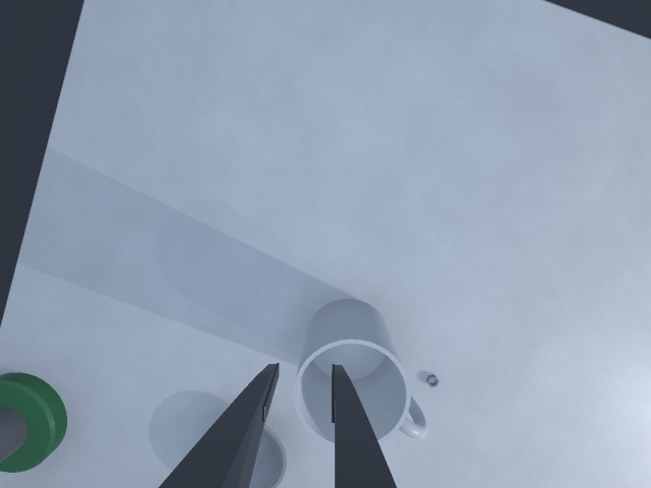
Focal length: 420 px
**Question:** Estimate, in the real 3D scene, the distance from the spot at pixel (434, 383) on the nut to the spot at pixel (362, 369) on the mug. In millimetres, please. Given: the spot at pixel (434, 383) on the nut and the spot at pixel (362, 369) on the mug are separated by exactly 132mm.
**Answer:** 132mm.

